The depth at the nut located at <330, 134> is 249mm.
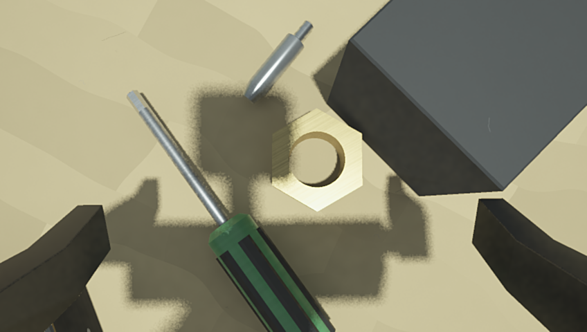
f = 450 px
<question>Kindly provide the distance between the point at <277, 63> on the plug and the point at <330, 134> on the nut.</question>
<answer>The straight-line distance between the point at <277, 63> on the plug and the point at <330, 134> on the nut is 55mm.</answer>
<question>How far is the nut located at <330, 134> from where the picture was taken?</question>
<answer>The nut located at <330, 134> sits 249mm from the camera.</answer>
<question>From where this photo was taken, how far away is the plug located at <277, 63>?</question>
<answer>Along the camera's viewing axis, the plug located at <277, 63> is 266mm out.</answer>
